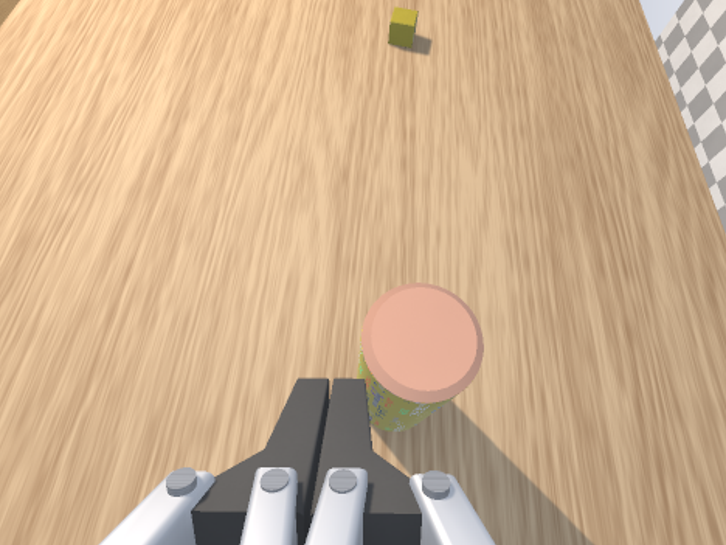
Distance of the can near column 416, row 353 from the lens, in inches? Around 6.8 inches
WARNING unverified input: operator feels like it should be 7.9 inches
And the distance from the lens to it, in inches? Around 6.8 inches
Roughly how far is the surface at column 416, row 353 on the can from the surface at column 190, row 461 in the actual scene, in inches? Around 7.5 inches
